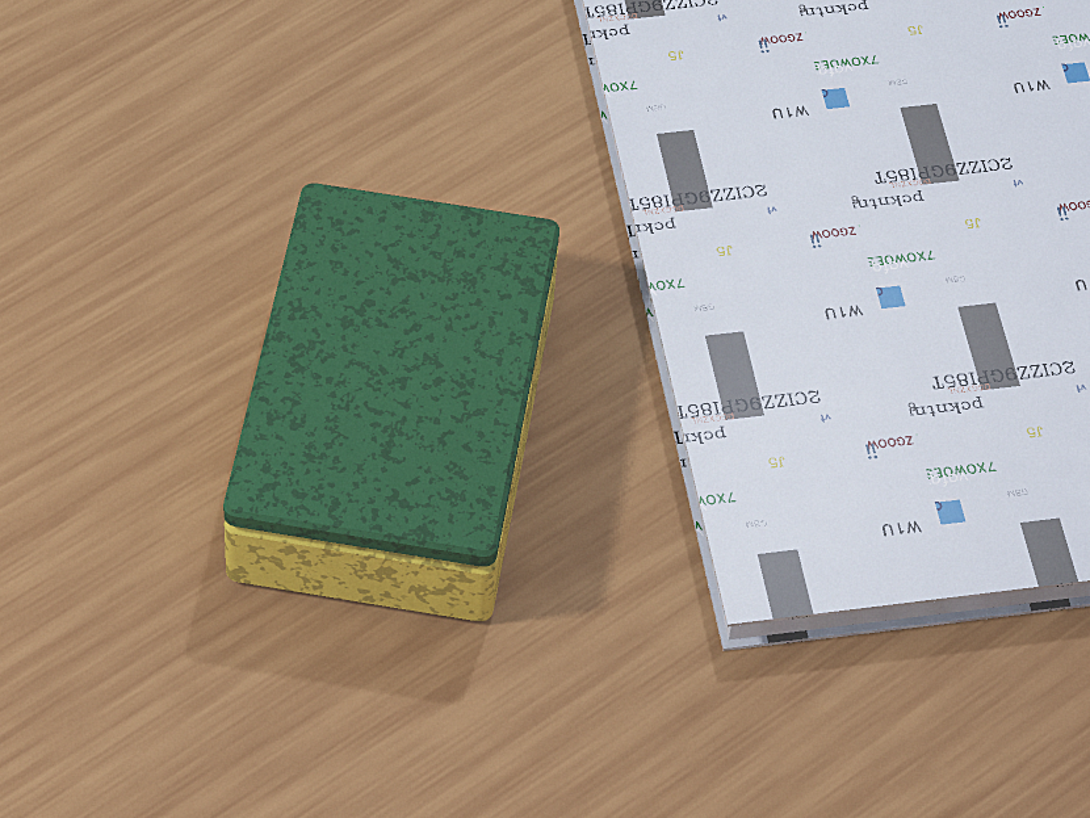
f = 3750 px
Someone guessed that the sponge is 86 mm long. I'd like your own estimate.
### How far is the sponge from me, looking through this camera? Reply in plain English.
Along the camera's viewing axis, the sponge is 807 mm out.

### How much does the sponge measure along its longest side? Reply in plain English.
The true length of the sponge, not its pixel size, is 93 mm.

